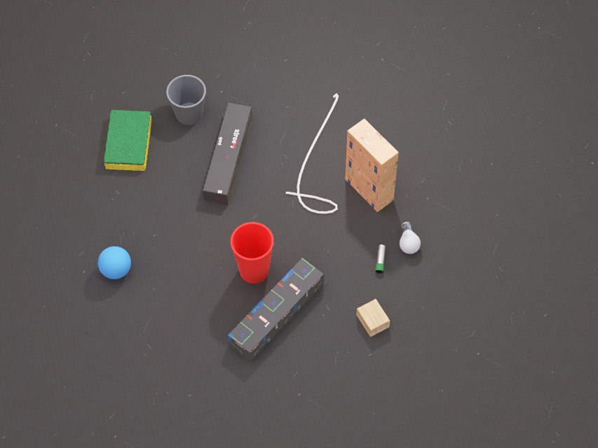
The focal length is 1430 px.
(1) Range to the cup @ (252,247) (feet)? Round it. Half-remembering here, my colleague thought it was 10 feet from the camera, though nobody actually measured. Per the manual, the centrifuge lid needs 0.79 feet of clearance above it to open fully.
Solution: 8 feet
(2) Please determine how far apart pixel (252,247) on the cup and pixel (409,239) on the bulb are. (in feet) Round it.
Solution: 1 foot
